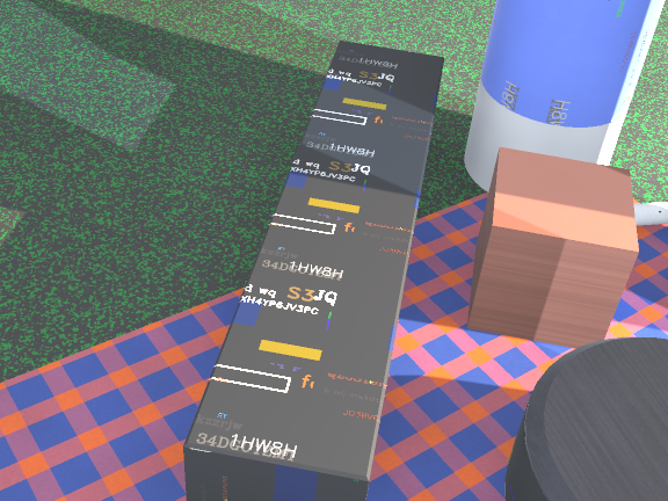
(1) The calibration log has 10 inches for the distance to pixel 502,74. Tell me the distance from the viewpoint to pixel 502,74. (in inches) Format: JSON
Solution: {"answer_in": 10}
